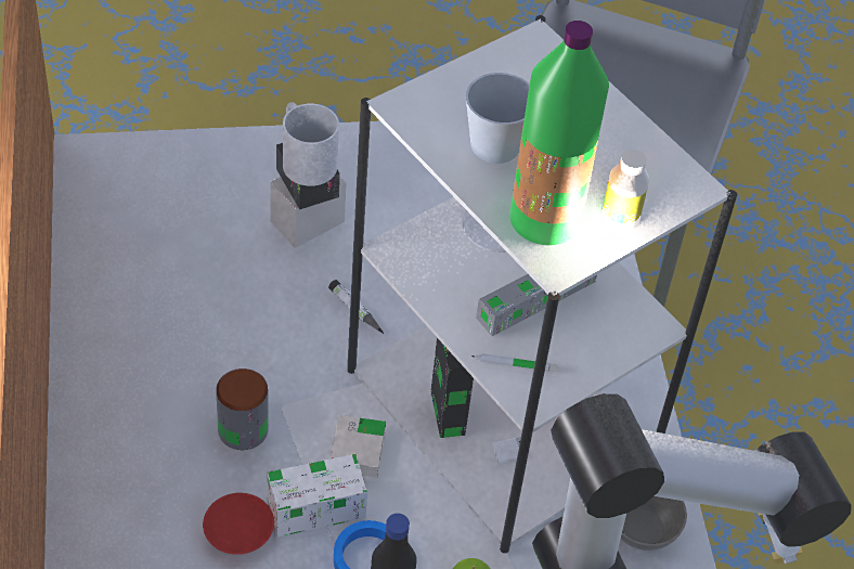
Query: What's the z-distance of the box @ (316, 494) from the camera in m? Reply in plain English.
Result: About 2.4 metres.
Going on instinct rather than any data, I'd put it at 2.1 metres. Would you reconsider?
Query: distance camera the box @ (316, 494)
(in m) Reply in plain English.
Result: Its depth is about 2.4 metres.
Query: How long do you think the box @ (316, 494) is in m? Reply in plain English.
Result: It comes to about 0.14 metres.
